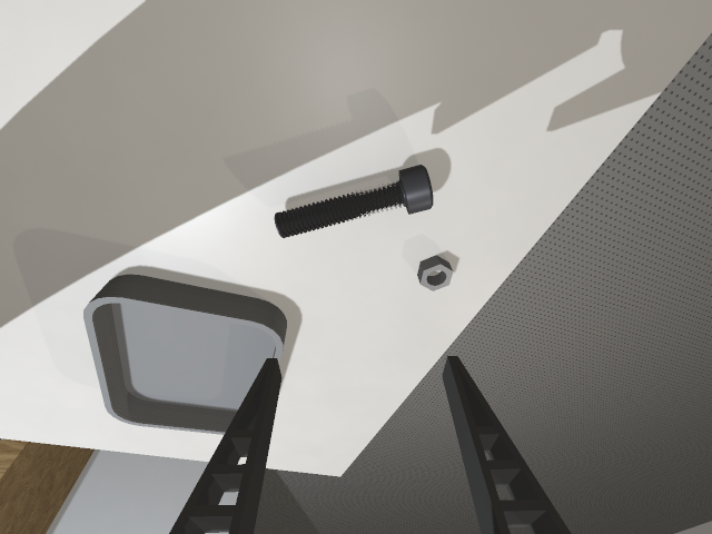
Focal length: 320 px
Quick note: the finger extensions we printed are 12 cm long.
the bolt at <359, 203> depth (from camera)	22 cm
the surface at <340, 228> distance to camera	25 cm
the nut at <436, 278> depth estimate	28 cm
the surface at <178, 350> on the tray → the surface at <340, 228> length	22 cm
